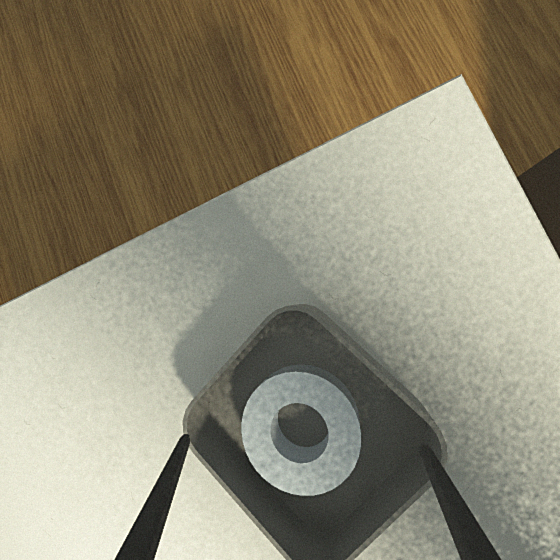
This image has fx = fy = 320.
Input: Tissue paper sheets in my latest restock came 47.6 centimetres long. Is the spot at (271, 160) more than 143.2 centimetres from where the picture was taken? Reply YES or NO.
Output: NO
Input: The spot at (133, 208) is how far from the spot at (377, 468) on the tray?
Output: 109.7 centimetres
